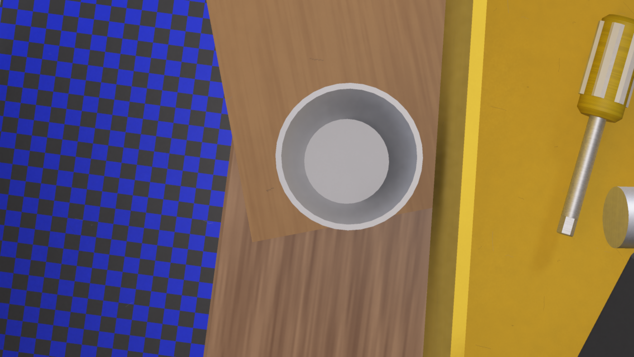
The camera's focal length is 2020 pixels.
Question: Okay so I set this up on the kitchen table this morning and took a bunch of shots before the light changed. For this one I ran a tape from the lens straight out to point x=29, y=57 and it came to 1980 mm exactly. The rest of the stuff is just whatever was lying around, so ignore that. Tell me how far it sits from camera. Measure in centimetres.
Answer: 198 centimetres

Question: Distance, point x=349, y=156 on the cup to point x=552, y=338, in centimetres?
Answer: 15.9 centimetres

